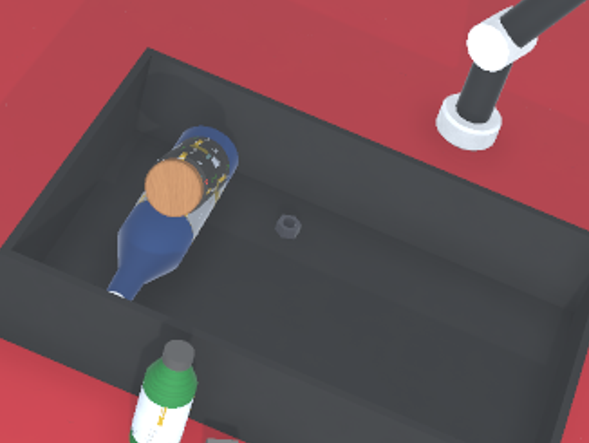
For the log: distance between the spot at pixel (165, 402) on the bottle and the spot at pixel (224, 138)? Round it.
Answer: Approximately 0.4m.
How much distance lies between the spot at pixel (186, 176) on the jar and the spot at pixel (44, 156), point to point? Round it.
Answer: Approximately 0.3m.
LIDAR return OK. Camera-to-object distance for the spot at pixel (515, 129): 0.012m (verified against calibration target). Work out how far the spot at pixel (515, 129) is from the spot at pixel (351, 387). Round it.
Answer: Approximately 0.6m.
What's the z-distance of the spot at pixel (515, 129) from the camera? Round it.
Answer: Roughly 2.3m. The 0.012m figure must have the wrong number or unit.
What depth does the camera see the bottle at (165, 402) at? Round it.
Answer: Approximately 1.7m.
